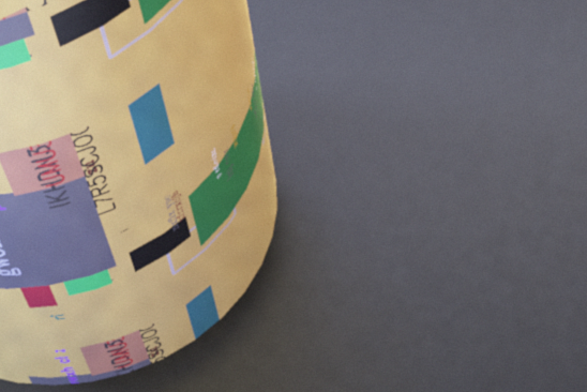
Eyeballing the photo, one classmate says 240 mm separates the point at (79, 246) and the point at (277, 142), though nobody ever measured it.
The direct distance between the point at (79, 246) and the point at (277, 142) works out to 83 mm.
